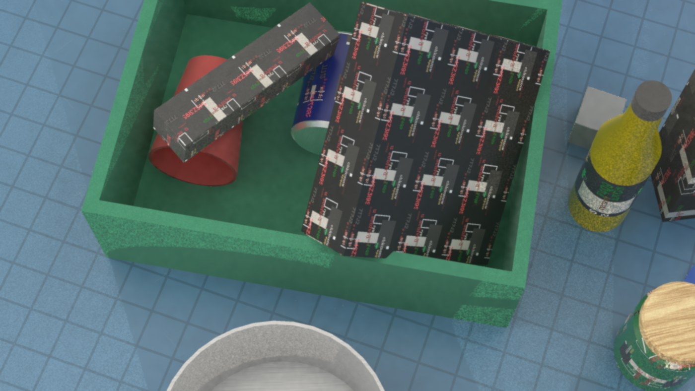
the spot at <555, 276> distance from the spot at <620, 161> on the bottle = 16 centimeters
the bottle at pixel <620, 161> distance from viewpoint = 102 centimeters
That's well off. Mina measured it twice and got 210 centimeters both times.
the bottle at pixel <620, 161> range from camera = 210 centimeters
